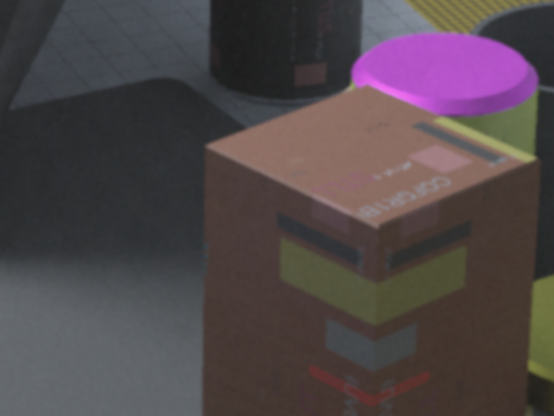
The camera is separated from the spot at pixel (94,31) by 157.9 centimeters.
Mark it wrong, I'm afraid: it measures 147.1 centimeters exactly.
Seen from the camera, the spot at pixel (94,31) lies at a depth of 147.1 centimeters.
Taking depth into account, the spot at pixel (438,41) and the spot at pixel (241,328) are 24.8 centimeters apart.
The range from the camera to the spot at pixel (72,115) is 139.6 centimeters.
